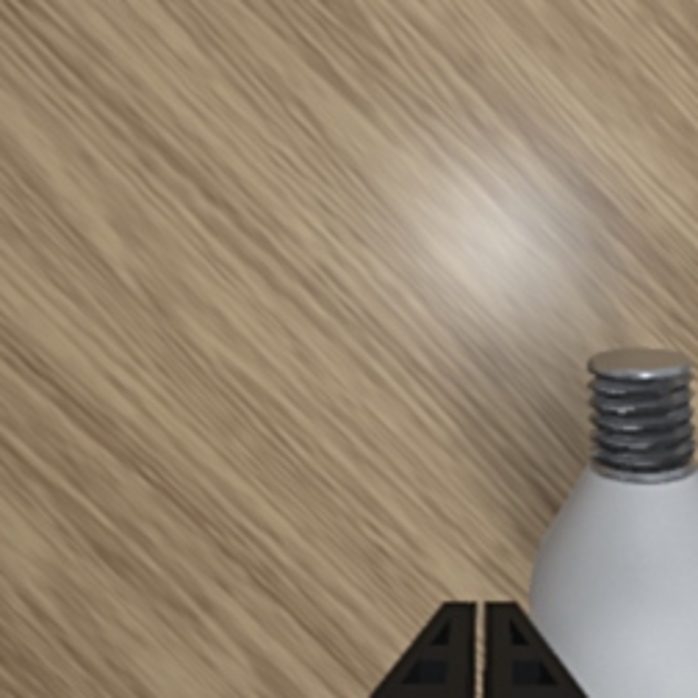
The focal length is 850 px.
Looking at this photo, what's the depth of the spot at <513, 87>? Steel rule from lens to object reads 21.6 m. I think there's been a mix-up: it looks like 21.6 centimeters, not 21.6 m.
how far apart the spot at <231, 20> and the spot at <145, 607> 16.1 centimeters
